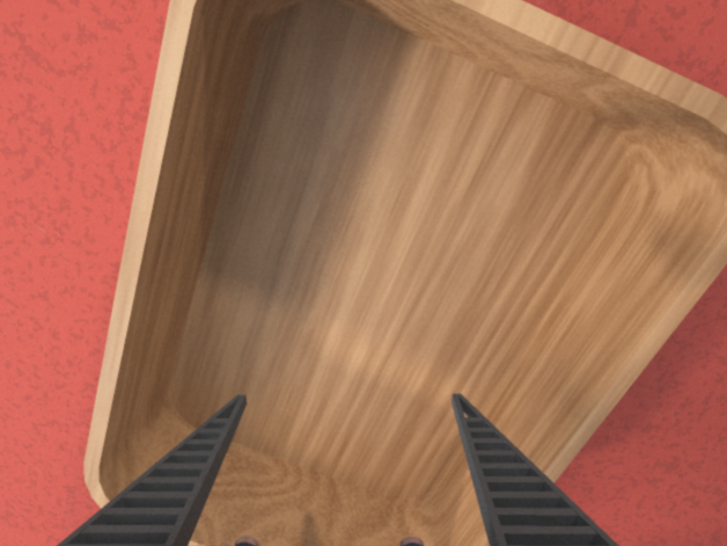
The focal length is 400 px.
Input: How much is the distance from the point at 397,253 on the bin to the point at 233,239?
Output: The distance is about 91 millimetres.
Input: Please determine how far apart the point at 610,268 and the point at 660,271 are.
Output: About 29 millimetres.
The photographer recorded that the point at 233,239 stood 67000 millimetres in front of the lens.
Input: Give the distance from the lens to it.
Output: It looks closer to 218 millimetres, so I'd double-check that 67000 millimetres.
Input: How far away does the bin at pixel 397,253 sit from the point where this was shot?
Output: Around 215 millimetres.
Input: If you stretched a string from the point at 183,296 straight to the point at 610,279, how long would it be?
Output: 214 millimetres
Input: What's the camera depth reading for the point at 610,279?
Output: That's 182 millimetres.
